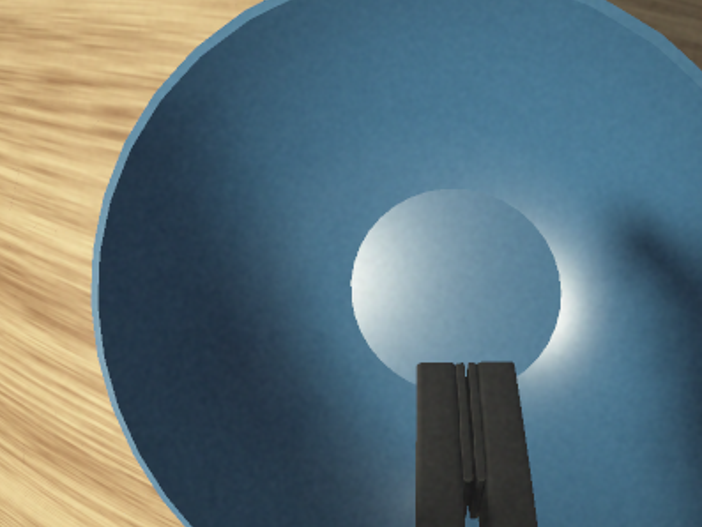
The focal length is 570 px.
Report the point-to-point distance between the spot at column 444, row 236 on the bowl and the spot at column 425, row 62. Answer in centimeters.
6.6
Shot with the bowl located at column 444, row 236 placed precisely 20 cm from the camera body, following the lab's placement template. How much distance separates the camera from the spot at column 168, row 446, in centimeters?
17.6
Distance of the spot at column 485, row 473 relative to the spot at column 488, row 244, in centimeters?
11.7
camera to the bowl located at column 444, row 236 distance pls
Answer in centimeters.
20
